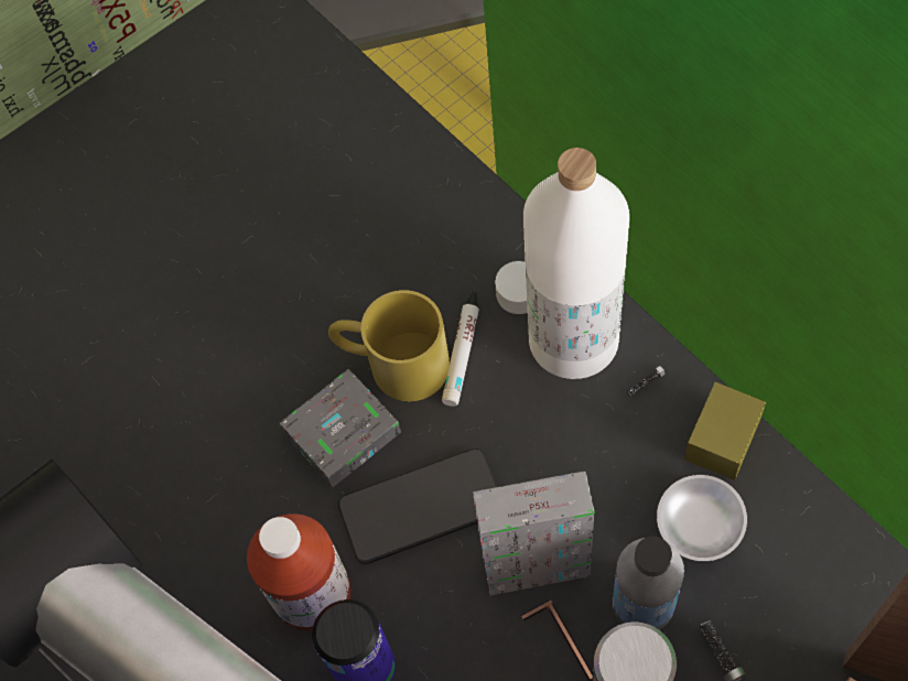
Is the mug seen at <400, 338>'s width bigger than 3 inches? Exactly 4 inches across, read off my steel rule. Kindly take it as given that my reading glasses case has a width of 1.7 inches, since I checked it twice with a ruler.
yes
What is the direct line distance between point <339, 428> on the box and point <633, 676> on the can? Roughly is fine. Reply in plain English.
Taking depth into account, point <339, 428> on the box and point <633, 676> on the can are 15 inches apart.
